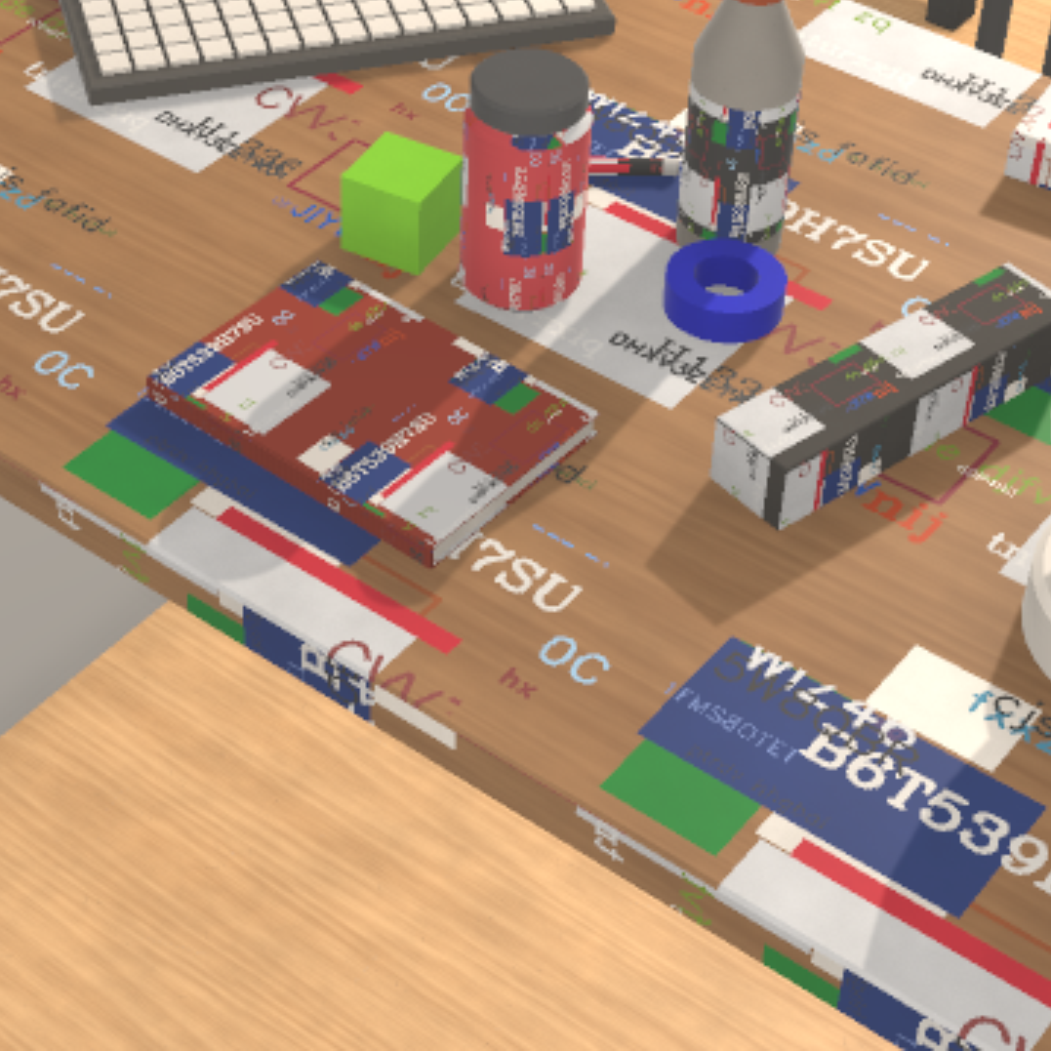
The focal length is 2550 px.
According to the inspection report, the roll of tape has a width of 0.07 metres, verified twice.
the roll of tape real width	0.07 metres
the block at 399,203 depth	1.55 metres
